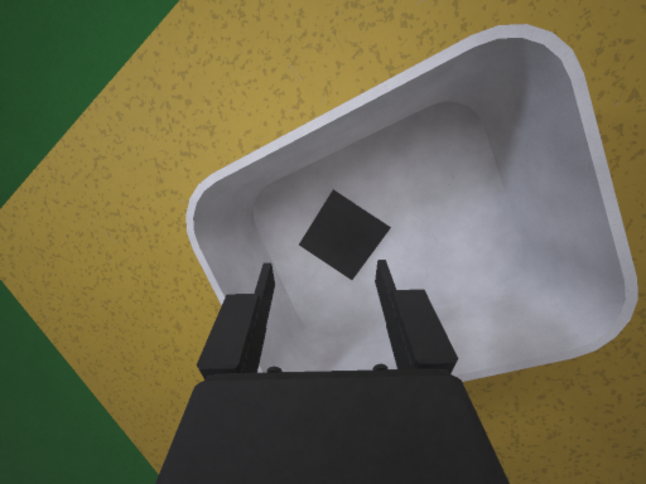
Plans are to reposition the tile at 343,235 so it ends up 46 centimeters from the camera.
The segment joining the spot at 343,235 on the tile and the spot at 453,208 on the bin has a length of 9.6 centimeters.
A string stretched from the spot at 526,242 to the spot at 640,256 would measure 8.9 centimeters.
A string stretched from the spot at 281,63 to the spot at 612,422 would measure 44 centimeters.
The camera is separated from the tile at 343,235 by 22.9 centimeters.
